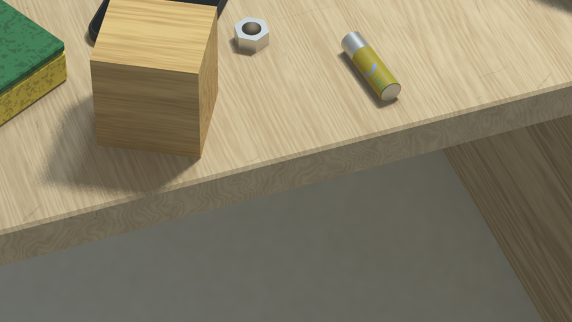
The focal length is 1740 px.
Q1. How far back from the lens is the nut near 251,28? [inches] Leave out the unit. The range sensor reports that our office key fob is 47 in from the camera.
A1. 42

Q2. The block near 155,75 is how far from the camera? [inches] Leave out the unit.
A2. 37.6

